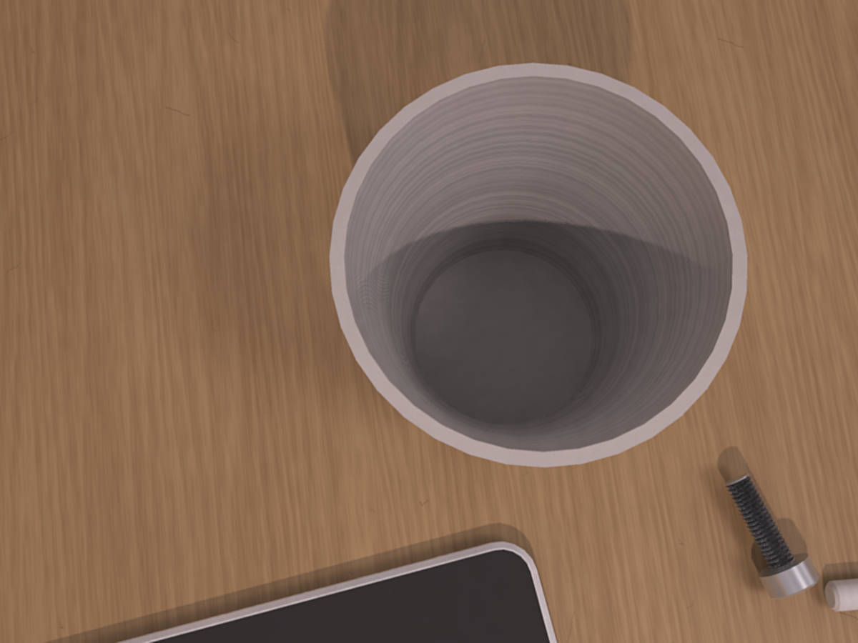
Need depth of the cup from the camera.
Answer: 27.9 centimetres.
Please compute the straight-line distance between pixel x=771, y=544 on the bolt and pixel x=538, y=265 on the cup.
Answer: 10.5 centimetres.
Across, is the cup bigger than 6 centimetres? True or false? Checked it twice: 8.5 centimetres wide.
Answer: True.
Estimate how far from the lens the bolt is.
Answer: 25.5 centimetres.
